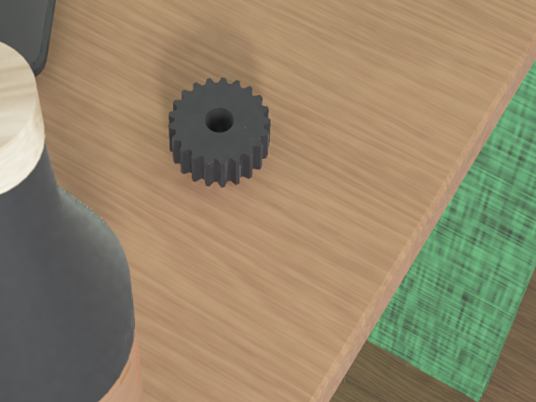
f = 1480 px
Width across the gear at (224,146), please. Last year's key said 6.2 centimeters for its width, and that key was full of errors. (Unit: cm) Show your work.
Depth: about 55.1 cm
Opposite edges: (169, 132), (269, 132)
Size in the image = 269 - 169 = 100 px
Actual size = depth * size in the image / focal length = 55.1 * 100 / 1480 = 3.7 cm
